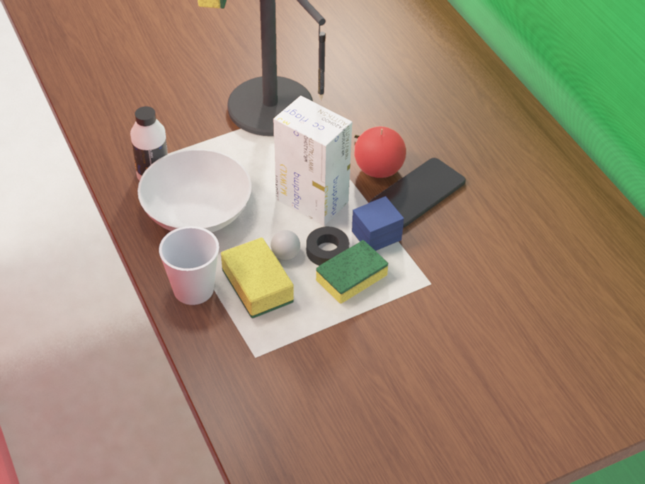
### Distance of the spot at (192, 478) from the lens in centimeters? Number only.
241

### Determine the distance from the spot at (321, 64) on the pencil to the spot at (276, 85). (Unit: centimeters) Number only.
22

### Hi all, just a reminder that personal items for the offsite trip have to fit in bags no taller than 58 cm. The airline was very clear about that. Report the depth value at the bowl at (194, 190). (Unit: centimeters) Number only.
169

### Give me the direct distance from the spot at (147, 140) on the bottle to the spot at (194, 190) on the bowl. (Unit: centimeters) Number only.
11

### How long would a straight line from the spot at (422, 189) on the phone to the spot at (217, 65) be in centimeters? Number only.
45

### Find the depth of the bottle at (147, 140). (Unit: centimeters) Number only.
163

